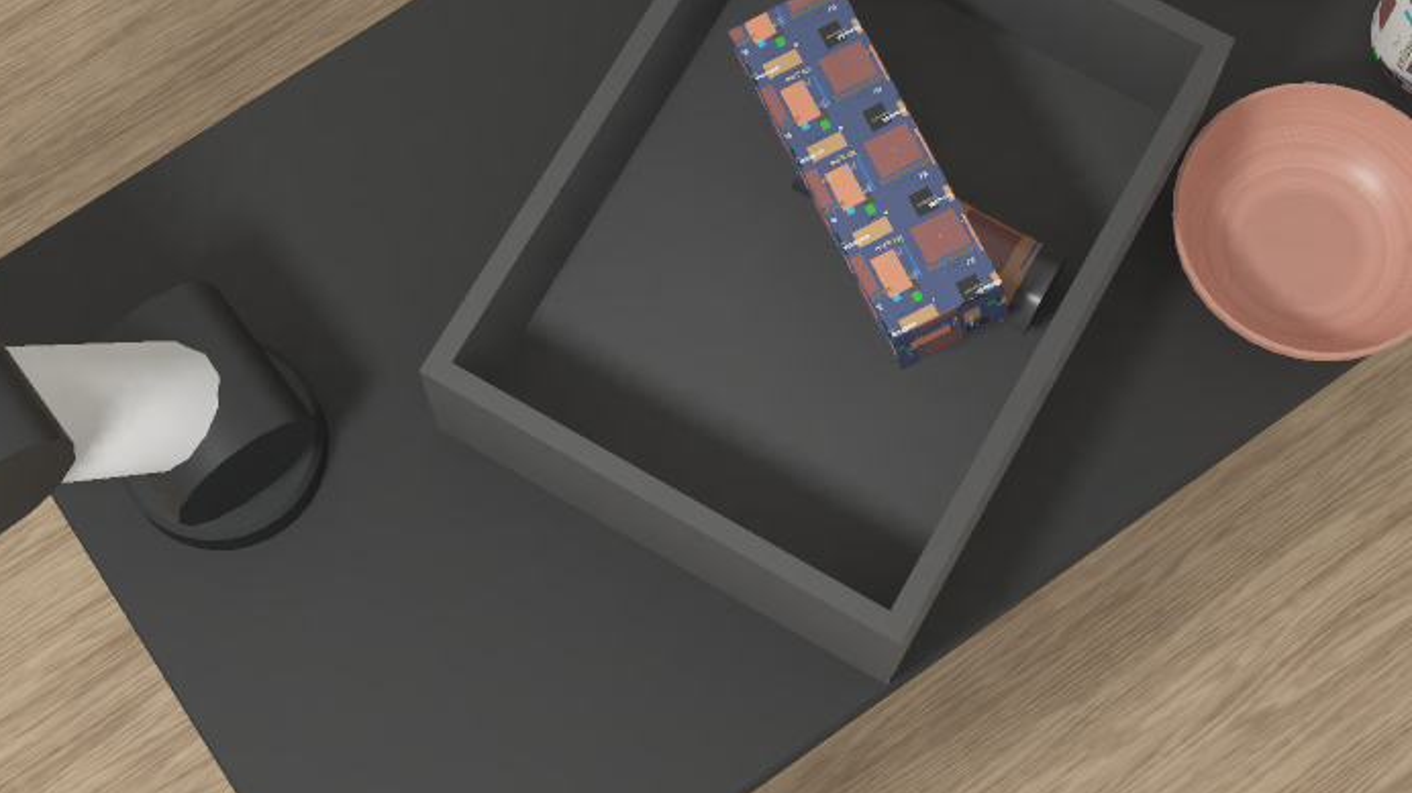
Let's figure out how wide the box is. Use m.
0.07 m
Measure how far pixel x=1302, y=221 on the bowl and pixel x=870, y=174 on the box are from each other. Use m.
0.29 m
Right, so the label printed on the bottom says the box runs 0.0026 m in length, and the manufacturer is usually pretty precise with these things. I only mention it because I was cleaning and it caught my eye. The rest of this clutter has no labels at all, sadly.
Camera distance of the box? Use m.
1.61 m
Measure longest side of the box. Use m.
I think there's been a mix-up: it looks like 0.22 m, not 0.0026 m.
